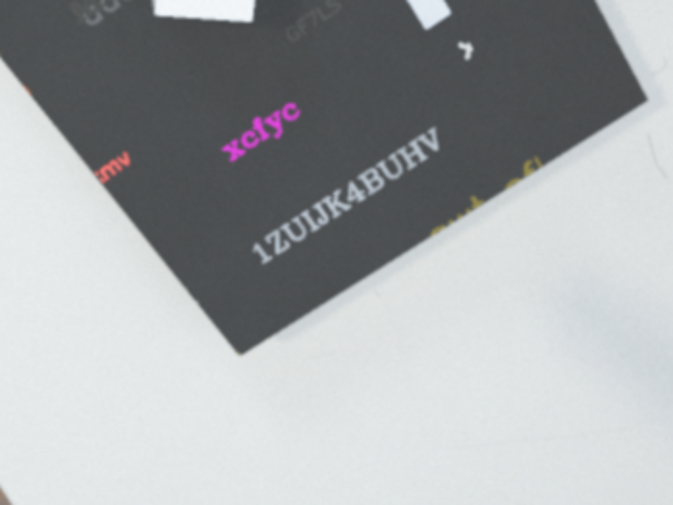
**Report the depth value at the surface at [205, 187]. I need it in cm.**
approx. 36.7cm

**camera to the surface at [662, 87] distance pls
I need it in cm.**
approx. 42.3cm

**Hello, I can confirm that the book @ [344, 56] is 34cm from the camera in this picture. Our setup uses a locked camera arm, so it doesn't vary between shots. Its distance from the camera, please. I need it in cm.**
34cm

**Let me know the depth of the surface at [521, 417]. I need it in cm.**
approx. 45.2cm

